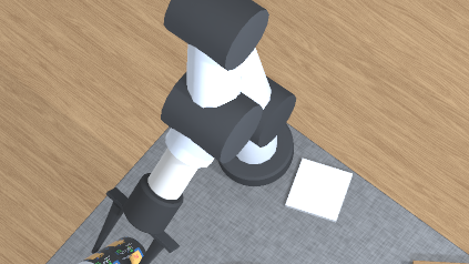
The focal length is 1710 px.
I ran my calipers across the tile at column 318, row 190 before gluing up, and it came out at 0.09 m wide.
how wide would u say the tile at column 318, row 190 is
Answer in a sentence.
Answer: The tile at column 318, row 190 measures 0.09 m across.
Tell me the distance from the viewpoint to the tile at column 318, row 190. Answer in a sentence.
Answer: Along the camera's viewing axis, the tile at column 318, row 190 is 2.88 m out.
